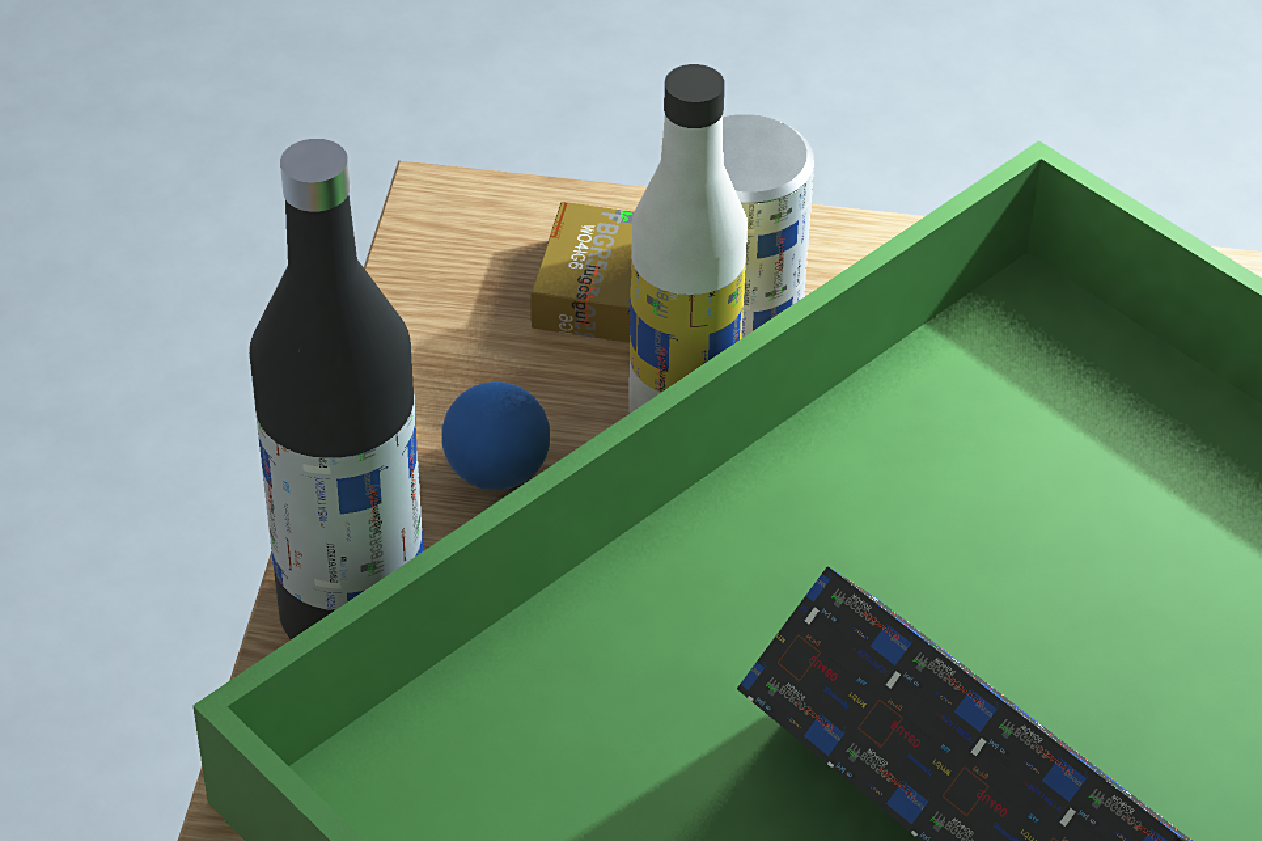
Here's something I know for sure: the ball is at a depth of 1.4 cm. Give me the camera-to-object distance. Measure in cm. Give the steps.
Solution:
1.4 cm can't be right, so I'll go by the picture.
True size ≈ 5.6 cm
Edge pixels: (457, 473), (533, 397)
Apparent size = √((533 − 457)² + (473 − 397)²) = 107 px
Focal length ≈ 2750 px
Distance from the camera = focal length × true size / apparent size = 2750 × 5.6 / 107 = 143.9 cm
